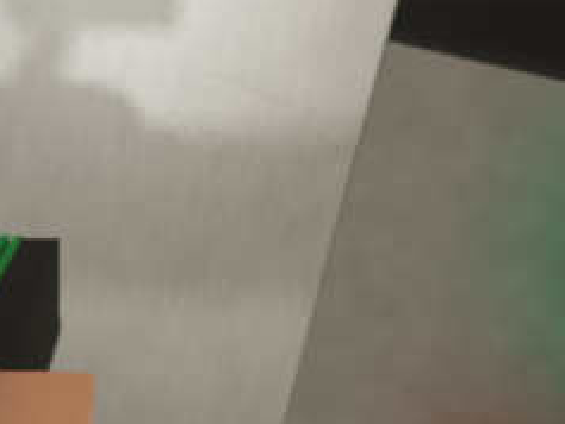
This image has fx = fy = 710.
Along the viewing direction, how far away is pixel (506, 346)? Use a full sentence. Along the camera's viewing axis, pixel (506, 346) is 52.7 in out.
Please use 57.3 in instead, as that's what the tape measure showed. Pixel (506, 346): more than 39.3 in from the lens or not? Yes
